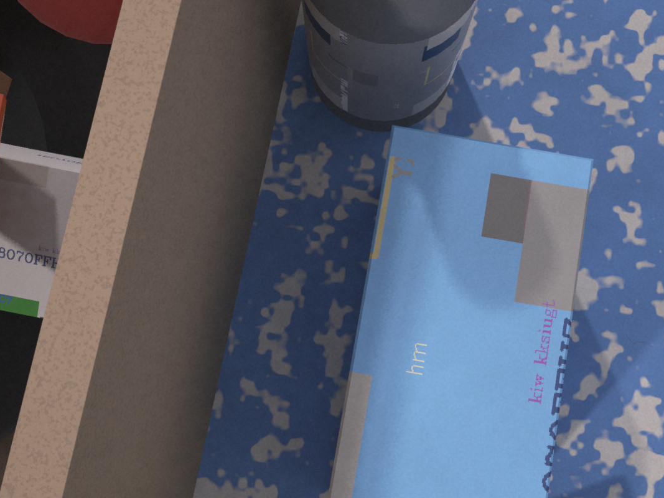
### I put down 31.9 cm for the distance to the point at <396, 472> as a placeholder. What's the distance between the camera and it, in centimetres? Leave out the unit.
25.7

